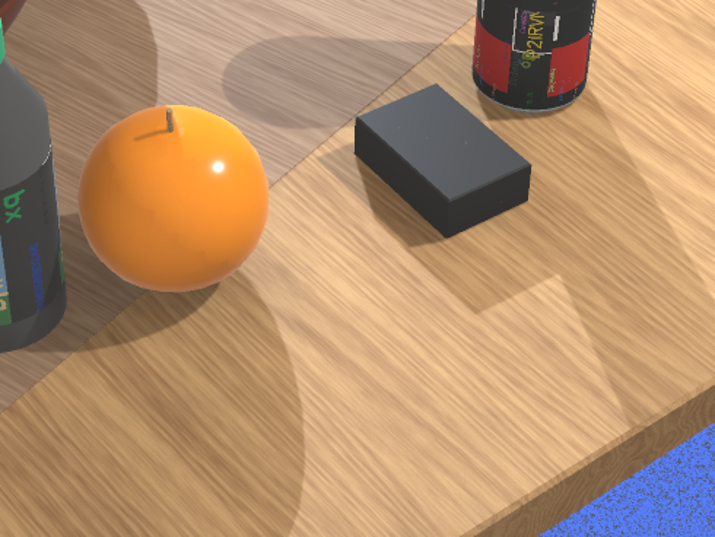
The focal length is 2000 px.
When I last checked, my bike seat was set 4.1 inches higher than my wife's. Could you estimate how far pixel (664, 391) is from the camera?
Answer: 30.9 inches
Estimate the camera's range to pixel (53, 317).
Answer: 31.4 inches
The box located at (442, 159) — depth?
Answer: 33.5 inches
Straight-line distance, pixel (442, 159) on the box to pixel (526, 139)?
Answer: 2.4 inches
